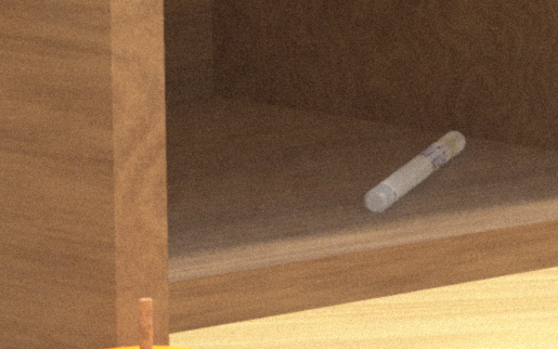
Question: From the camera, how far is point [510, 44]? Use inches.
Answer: 48.1 in.

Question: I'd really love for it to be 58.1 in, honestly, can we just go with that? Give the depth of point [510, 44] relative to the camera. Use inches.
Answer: 48.1 in.

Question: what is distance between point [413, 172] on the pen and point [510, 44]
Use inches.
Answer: 4.4 in.

